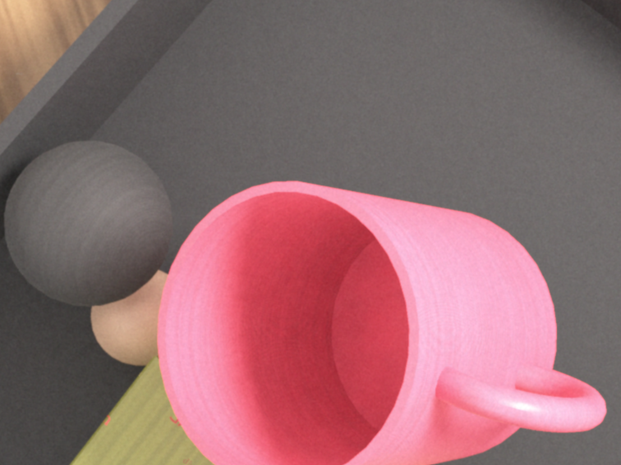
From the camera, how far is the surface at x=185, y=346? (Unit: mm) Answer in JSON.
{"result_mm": 400}
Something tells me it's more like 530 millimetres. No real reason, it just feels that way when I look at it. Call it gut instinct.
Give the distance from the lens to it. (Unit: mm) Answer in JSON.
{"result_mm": 400}
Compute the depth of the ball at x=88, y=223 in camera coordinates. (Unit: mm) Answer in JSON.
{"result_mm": 447}
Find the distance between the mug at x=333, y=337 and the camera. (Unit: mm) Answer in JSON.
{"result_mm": 479}
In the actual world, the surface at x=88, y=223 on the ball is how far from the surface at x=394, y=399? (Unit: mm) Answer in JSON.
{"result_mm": 129}
